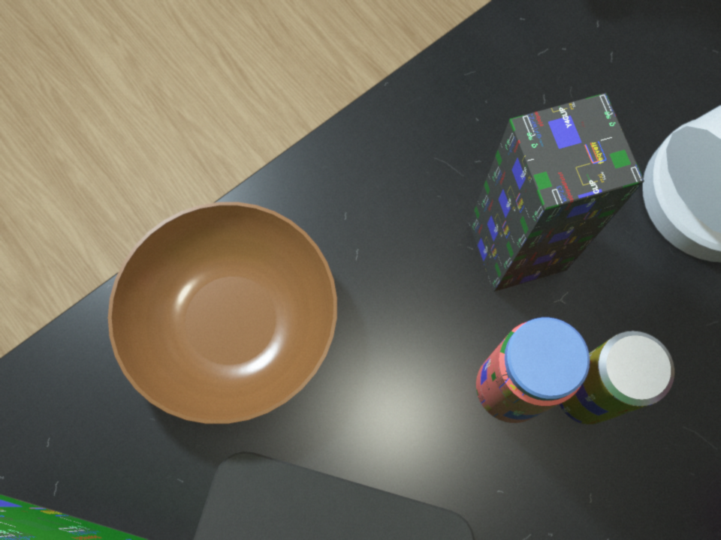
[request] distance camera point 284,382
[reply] approximately 26 inches
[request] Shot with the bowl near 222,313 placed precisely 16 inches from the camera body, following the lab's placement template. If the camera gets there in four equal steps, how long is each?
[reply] 4 inches
